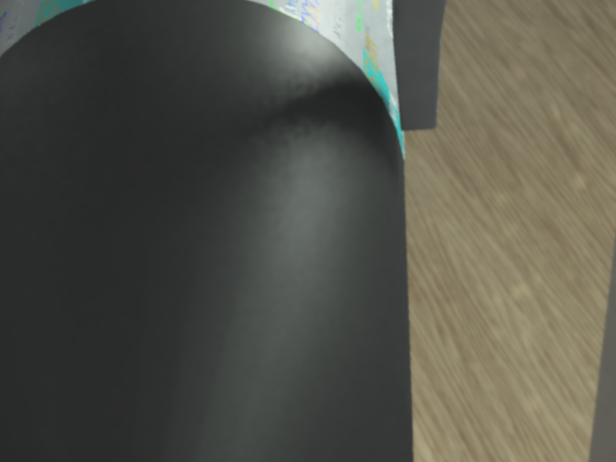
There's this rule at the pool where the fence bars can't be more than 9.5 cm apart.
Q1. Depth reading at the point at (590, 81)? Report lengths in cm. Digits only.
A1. 251.6

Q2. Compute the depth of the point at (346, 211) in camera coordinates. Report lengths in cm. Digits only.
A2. 36.5

